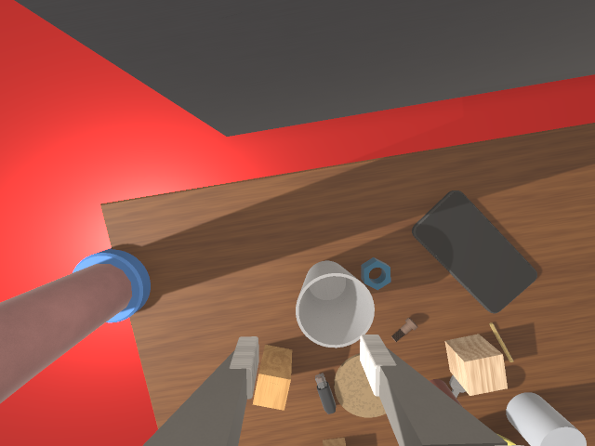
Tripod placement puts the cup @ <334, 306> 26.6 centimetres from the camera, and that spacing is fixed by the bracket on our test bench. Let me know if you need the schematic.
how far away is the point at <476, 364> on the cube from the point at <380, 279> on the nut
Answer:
11 centimetres.
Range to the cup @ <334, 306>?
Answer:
26.6 centimetres.
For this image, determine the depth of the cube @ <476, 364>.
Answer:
25.2 centimetres.
